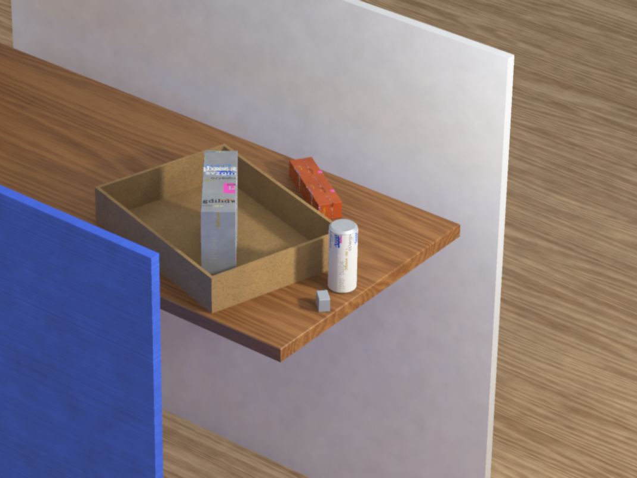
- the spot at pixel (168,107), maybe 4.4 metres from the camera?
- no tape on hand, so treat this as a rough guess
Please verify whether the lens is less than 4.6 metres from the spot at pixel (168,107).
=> no
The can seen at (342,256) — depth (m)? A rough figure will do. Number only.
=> 5.1
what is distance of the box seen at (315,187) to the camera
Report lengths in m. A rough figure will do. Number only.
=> 5.5
